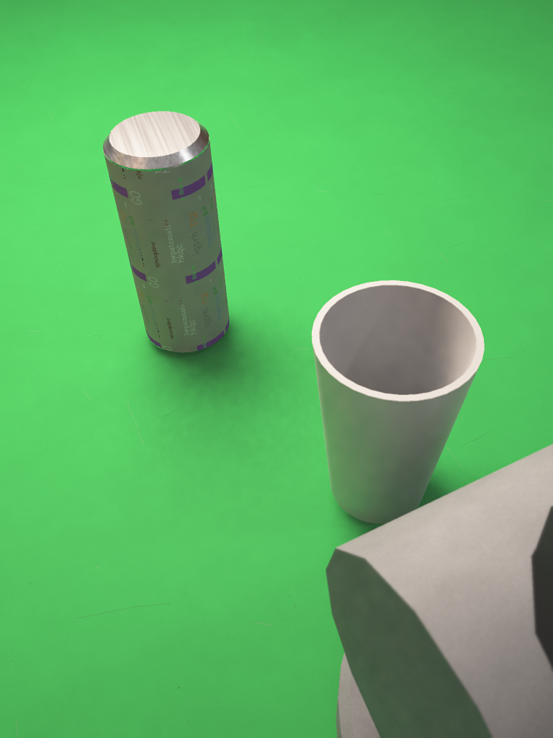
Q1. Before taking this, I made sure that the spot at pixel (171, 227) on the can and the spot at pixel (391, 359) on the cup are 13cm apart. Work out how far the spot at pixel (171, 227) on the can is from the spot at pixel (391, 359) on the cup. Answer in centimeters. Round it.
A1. I get 13cm.

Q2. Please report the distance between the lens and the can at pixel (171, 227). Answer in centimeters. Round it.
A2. The depth is 35cm.

